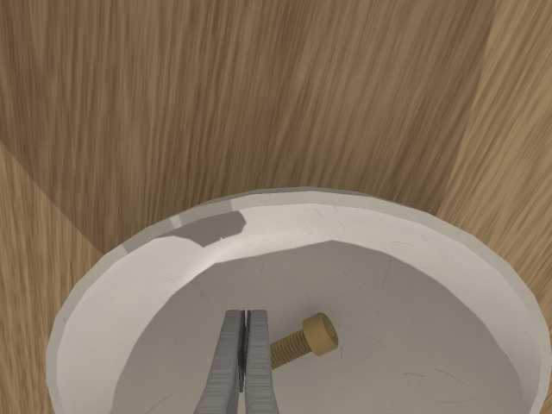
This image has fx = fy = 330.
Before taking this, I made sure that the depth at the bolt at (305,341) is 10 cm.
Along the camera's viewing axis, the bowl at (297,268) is 9.9 cm out.
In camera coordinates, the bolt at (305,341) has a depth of 10 cm.
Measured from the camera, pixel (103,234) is 9.7 cm away.
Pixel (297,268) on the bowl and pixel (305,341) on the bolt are 2.2 cm apart.
